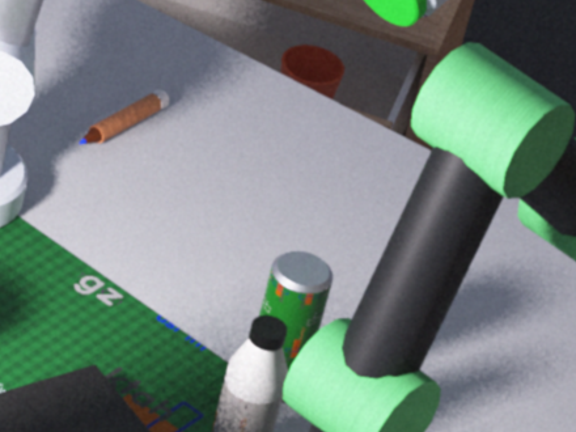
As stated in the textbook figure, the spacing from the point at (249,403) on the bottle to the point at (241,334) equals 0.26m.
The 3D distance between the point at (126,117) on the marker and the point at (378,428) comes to 0.81m.
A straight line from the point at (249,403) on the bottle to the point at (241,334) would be 0.26m long.
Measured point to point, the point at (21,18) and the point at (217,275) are 0.38m apart.
